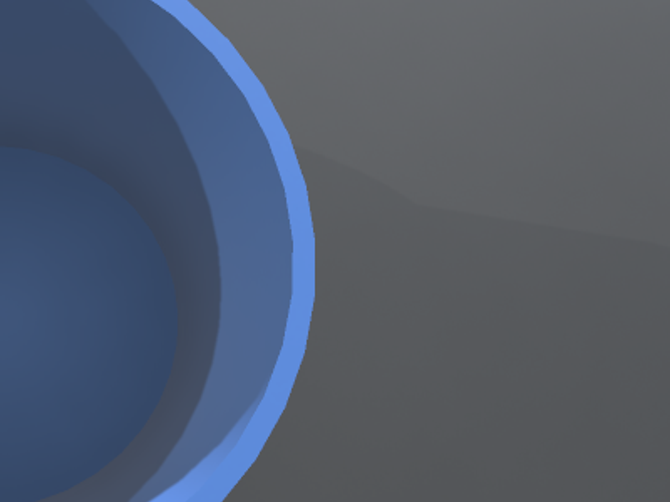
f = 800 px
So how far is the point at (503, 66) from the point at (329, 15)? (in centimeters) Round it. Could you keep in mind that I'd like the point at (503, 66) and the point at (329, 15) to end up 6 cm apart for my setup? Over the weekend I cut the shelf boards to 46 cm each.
about 5 cm

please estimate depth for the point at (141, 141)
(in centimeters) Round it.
about 14 cm

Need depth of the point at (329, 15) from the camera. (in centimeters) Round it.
about 21 cm

